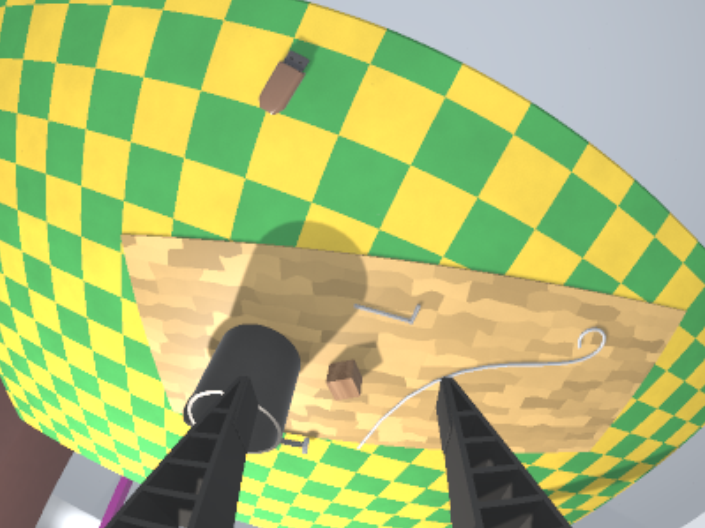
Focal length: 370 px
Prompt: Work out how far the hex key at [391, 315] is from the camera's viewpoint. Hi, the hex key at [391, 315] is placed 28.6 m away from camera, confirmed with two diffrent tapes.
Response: I think there's been a mix-up: it looks like 28.6 centimeters, not 28.6 m.

